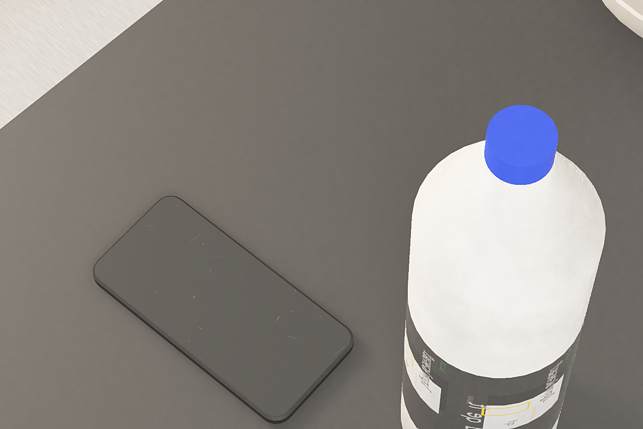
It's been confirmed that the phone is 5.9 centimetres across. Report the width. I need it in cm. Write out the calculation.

True size ≈ 5.9 cm (your figure)
No estimate is needed, so the answer is 5.9 cm.
